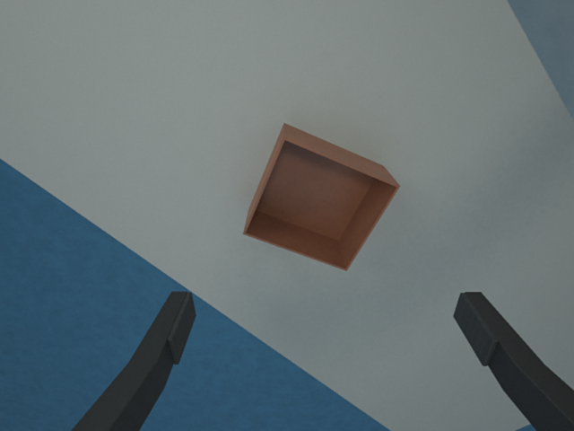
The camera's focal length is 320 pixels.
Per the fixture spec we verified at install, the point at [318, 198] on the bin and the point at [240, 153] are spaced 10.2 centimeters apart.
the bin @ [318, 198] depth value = 36.8 centimeters
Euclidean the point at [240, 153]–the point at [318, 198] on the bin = 10.2 centimeters
